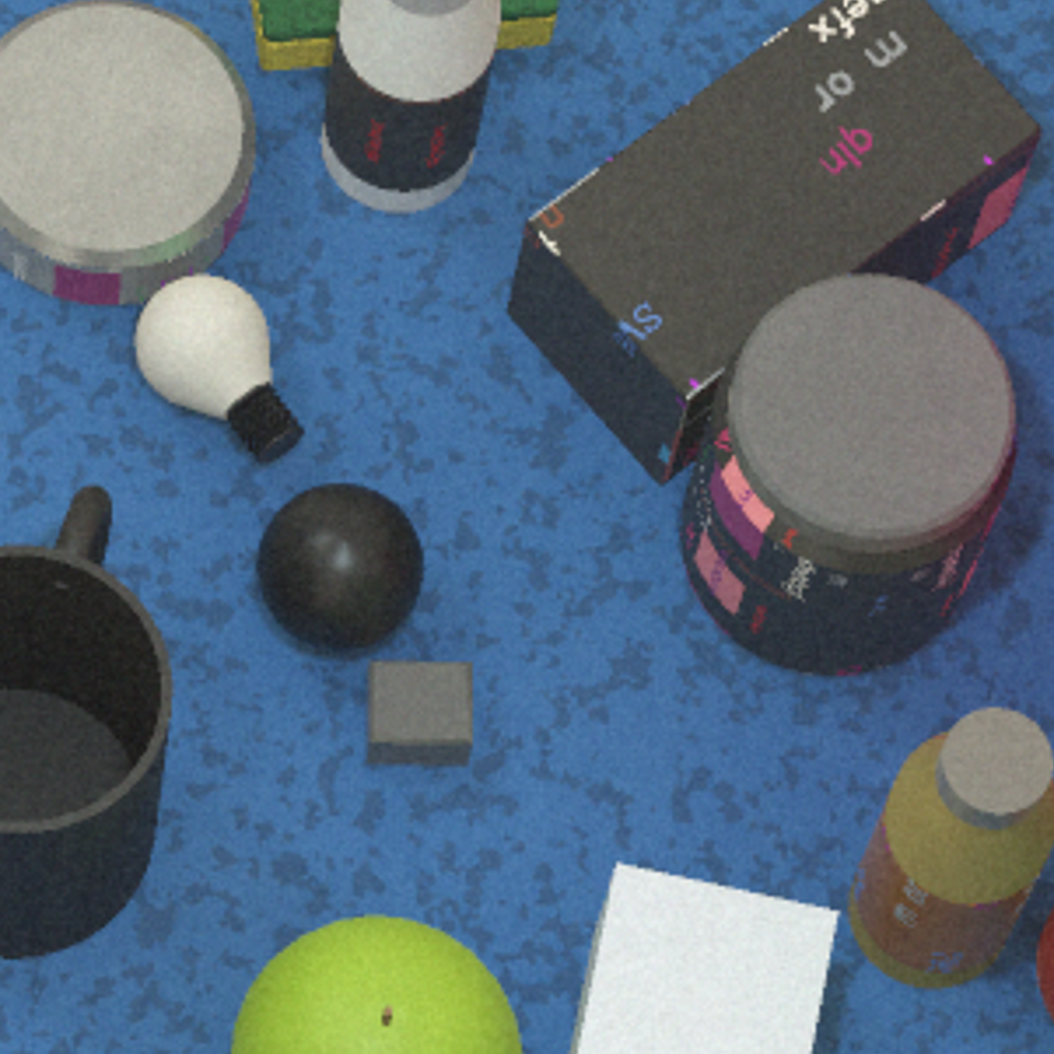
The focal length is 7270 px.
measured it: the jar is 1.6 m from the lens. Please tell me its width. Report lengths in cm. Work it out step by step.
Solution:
Distance from the camera = 160.0 cm (your figure)
Opposite edges: (708, 416), (986, 531)
Apparent span = √((986 − 708)² + (531 − 416)²) = 301 px
Real span = distance from the camera × apparent span ÷ focal length = 160.0 × 301 ÷ 7270 = 6.6 cm
